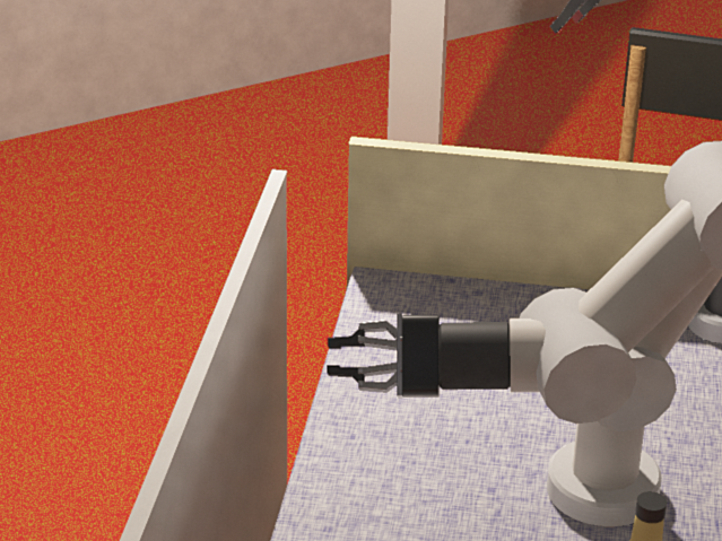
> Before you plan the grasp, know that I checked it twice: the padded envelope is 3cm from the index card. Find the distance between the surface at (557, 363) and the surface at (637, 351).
About 16cm
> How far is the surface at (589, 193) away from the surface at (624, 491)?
About 52cm
